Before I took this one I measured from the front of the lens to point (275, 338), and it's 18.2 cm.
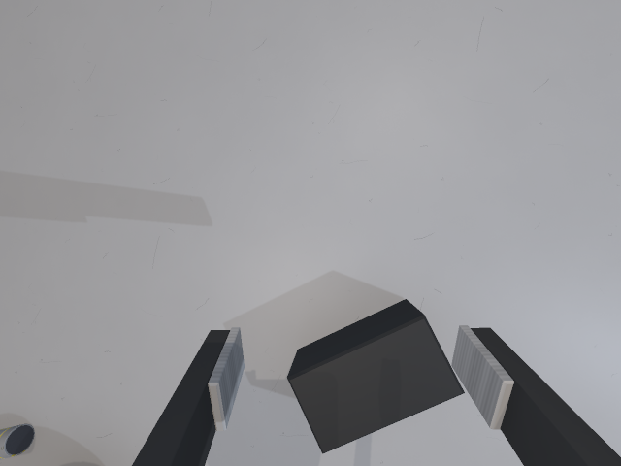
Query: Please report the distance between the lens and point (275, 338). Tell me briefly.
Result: 18.2 cm.
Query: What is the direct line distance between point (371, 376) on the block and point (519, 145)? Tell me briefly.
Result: It comes to 16.4 cm.
